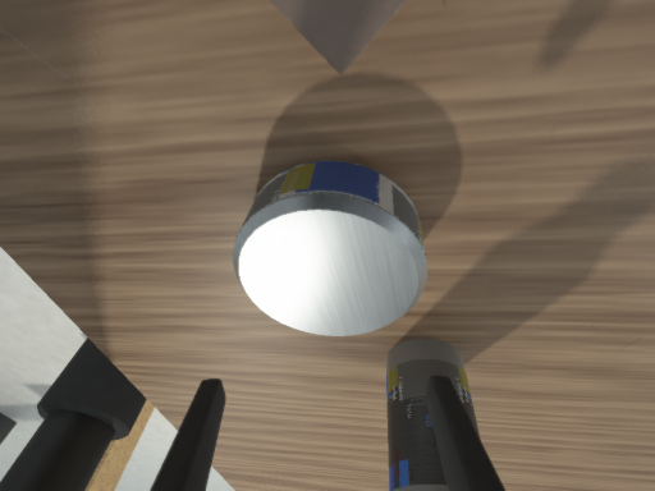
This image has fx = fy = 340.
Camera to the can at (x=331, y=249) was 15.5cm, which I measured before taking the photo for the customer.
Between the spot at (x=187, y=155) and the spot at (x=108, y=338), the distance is 22.5cm.
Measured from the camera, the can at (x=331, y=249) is 15.5cm away.
